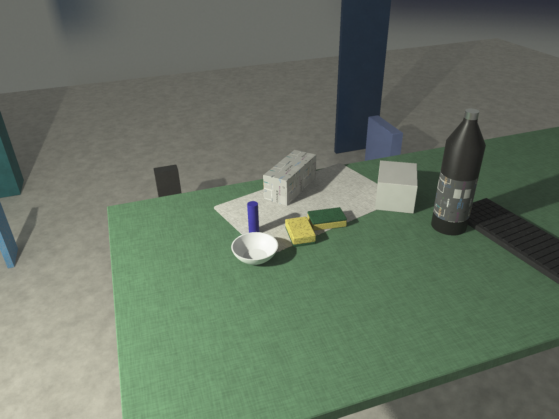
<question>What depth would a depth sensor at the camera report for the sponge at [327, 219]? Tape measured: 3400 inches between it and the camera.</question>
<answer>3400 inches can't be right. It looks like about 48.7 inches.</answer>
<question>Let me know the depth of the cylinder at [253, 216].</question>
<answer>Close to 47 inches.</answer>
